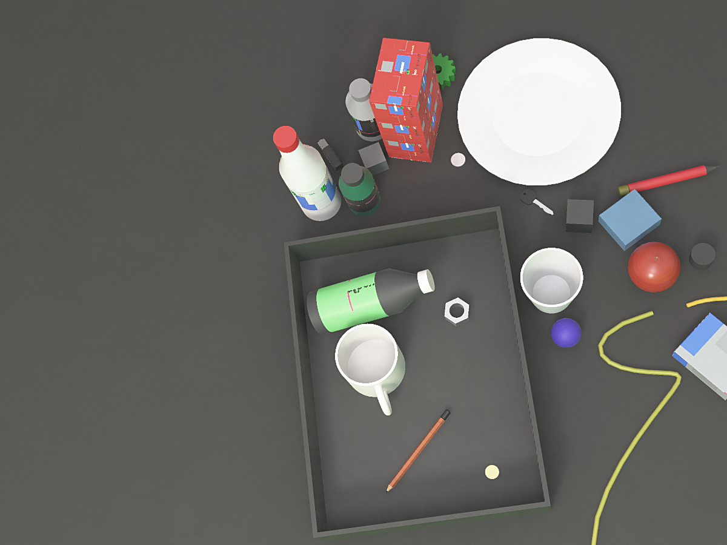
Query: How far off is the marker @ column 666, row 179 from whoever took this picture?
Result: 4.9 feet
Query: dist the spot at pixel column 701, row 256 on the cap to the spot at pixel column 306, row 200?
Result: 1.8 feet
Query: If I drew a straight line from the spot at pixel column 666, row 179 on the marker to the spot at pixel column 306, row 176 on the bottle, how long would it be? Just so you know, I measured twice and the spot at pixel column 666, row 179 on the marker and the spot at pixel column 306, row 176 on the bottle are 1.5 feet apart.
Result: 1.5 feet
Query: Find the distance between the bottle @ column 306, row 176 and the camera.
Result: 4.3 feet
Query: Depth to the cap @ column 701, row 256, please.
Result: 4.3 feet
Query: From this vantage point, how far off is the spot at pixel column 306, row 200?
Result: 4.5 feet
